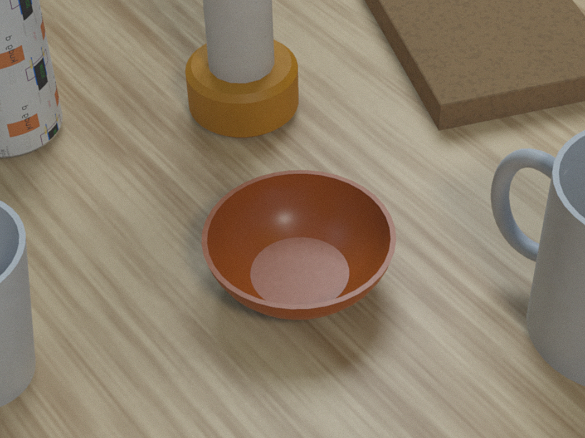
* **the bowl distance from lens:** 26.7 inches
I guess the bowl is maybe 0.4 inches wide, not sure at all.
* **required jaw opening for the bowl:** 4.1 inches
